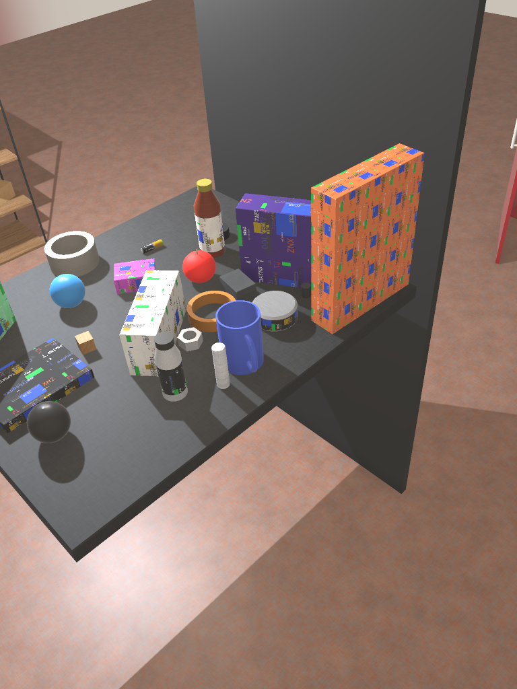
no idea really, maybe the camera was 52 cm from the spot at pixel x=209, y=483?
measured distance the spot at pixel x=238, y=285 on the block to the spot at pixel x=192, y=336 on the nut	14 cm
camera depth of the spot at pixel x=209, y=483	183 cm
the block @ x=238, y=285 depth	123 cm
